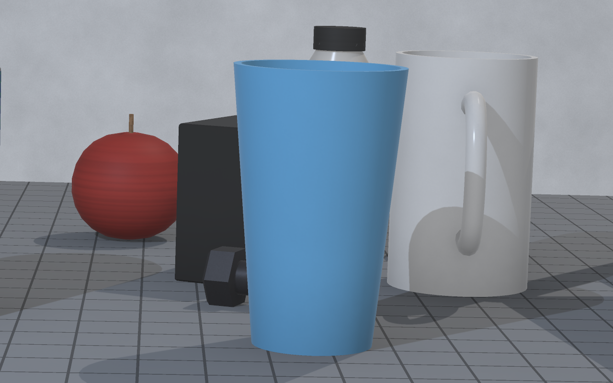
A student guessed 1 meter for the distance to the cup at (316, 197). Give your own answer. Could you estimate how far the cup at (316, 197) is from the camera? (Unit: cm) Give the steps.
Actual size ~ 5.9 cm
Edges: (243, 205), (389, 210)
Size in pixels = sqrt((389 - 243)**2 + (210 - 205)**2) = 146 px
Focal length ~ 2010 px
Distance from the camera = focal length * actual size / size in pixels = 2010 * 5.9 / 146 = 81.2 cm
